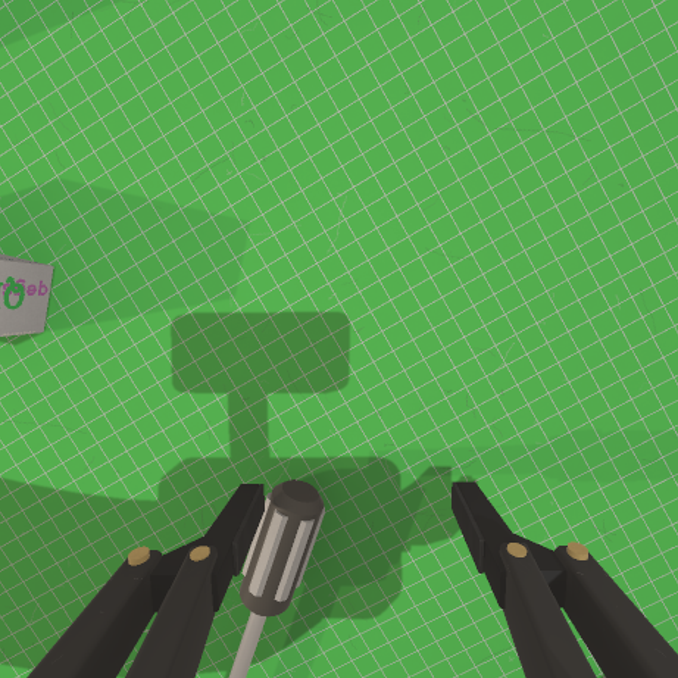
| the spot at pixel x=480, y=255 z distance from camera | 13.9 centimeters |
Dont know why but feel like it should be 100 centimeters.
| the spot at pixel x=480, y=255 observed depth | 13.9 centimeters |
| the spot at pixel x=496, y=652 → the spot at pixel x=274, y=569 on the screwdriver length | 10.1 centimeters |
